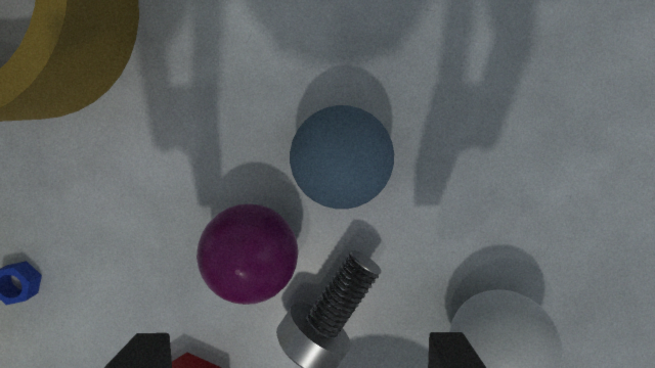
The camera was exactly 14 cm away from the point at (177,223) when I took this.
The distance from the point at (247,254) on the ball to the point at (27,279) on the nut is 8 cm.
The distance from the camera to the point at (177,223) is 14 cm.
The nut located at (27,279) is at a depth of 13.8 cm.
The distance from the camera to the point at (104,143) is 13.6 cm.
